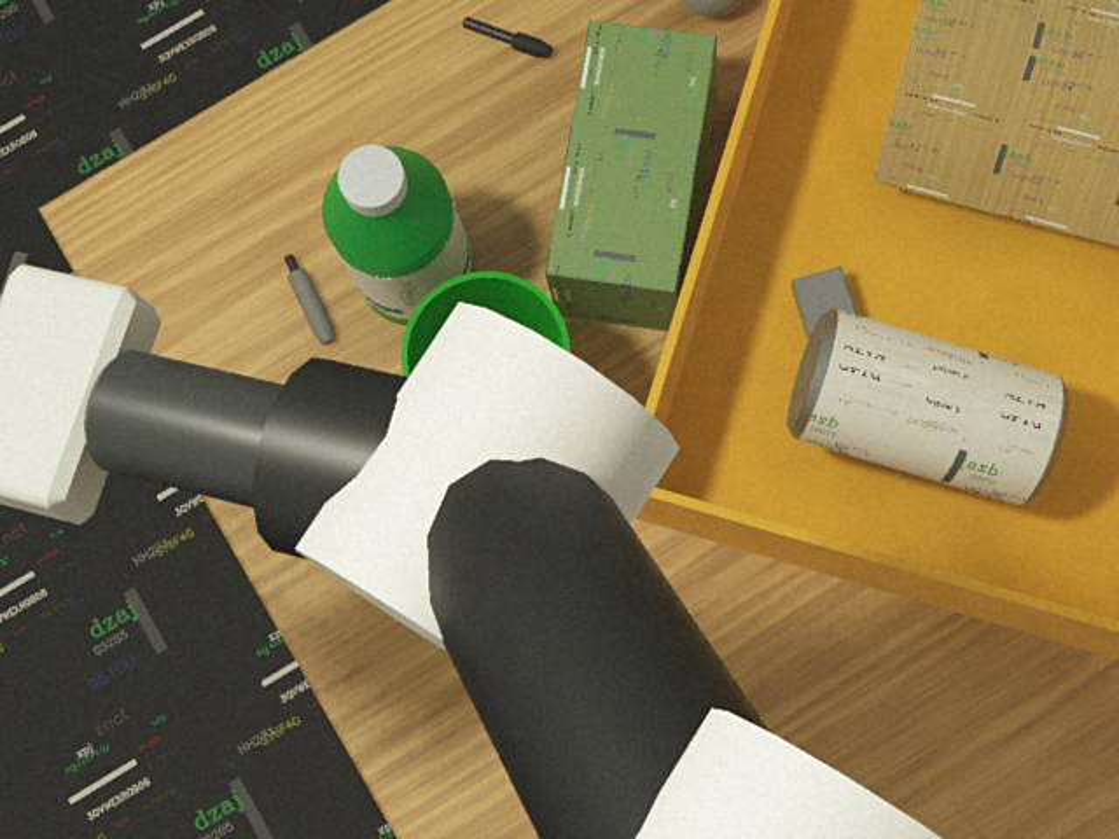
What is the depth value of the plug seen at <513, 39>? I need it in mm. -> 1105 millimetres
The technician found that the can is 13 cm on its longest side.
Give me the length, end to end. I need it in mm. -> 130 millimetres
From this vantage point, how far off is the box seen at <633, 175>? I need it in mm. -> 1028 millimetres
